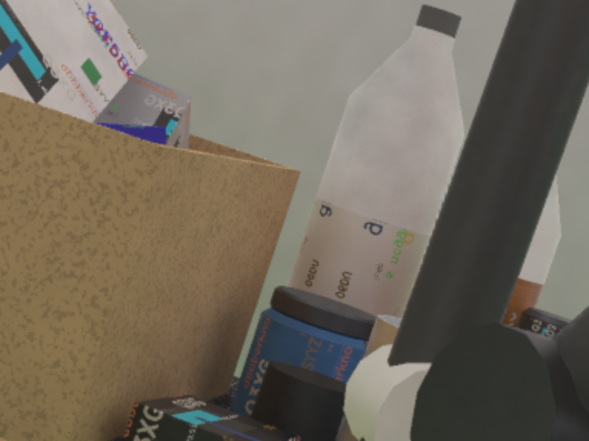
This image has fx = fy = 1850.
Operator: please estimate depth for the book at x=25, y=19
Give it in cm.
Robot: 113.8 centimetres.
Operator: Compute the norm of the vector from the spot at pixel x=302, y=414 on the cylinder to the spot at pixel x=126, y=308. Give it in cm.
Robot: 16.7 centimetres.
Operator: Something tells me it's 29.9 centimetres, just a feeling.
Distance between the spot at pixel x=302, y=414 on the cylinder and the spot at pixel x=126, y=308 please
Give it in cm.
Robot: 16.7 centimetres.
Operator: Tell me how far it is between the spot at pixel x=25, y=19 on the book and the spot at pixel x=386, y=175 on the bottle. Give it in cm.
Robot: 29.8 centimetres.
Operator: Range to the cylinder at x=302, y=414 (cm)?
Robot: 110.3 centimetres.
